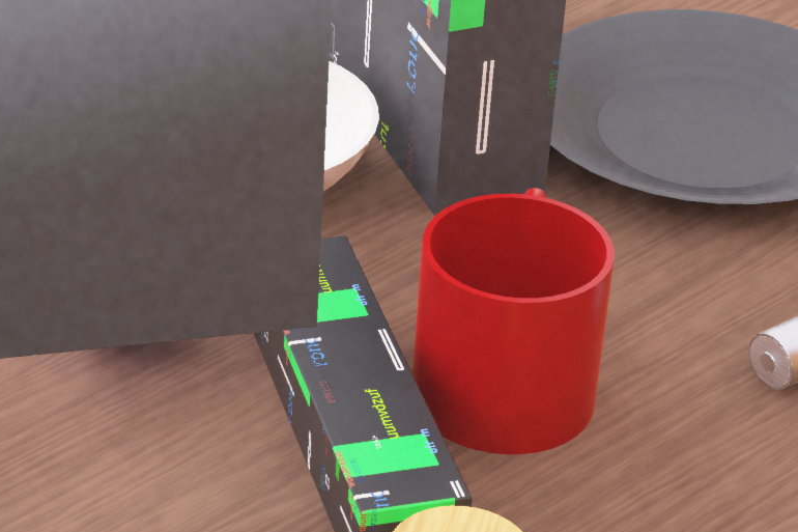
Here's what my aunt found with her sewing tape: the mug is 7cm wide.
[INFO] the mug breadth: 7cm
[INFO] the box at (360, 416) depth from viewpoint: 93cm
